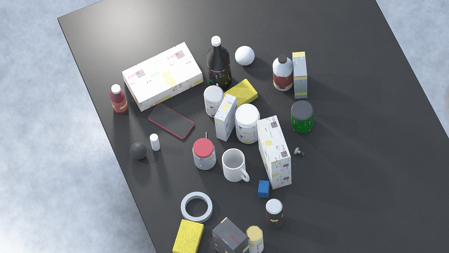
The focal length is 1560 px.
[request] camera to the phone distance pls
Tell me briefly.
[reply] I'd say 5.26 m.
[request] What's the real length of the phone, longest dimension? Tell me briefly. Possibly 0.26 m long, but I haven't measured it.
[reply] Estimated 0.15 m.
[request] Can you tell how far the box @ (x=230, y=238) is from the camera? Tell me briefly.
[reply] Looks like 4.92 m.
